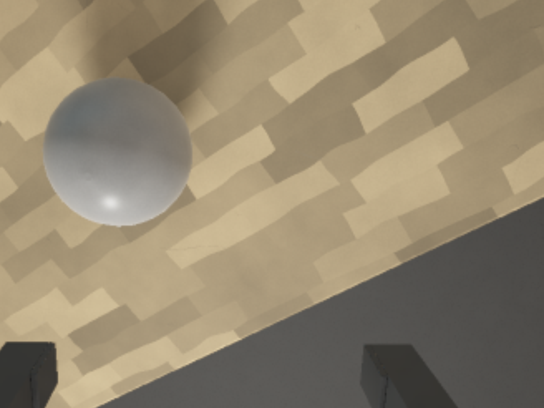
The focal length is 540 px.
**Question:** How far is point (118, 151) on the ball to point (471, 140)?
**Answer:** 157 millimeters

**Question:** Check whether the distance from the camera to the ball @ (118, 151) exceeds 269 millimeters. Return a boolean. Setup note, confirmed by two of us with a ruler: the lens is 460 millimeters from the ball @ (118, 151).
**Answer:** true

